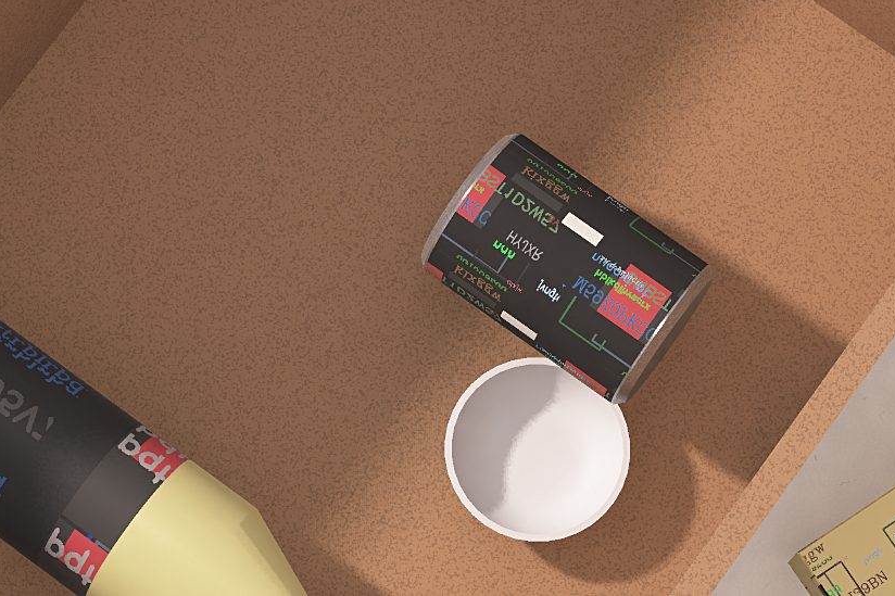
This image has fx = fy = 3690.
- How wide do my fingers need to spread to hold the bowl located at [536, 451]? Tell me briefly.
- The bowl located at [536, 451]: about 0.08 metres.
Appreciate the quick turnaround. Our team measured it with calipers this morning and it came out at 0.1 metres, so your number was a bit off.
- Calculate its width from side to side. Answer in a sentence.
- It's 0.1 metres.
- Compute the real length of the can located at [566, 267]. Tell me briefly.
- 0.14 metres end to end.
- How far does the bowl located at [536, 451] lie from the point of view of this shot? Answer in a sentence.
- The depth is 2.04 metres.
